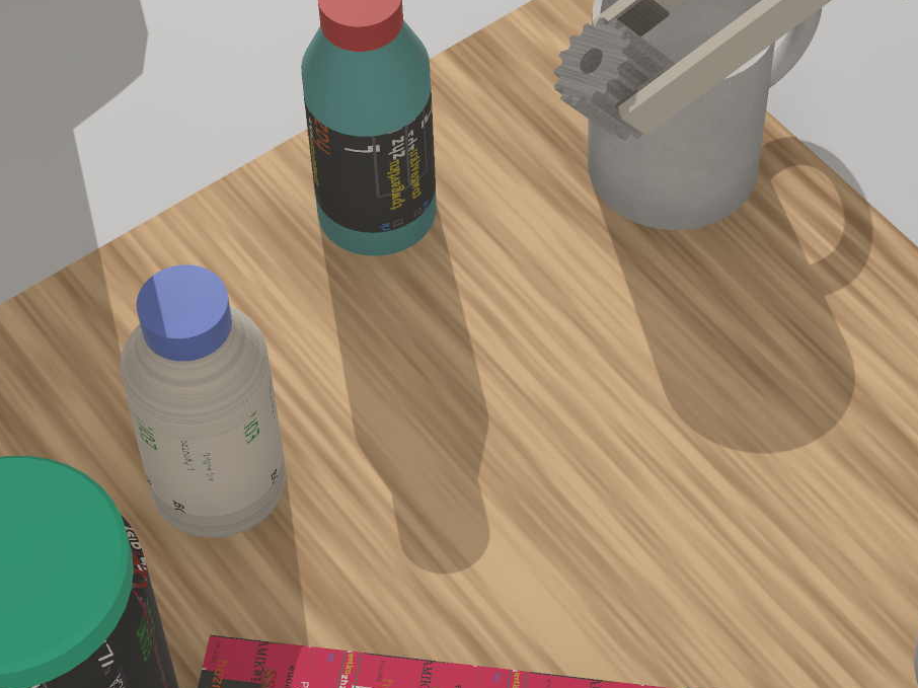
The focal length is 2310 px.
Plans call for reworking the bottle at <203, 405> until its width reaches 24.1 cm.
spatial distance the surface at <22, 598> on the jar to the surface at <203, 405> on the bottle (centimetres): 11.3
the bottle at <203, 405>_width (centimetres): 4.9
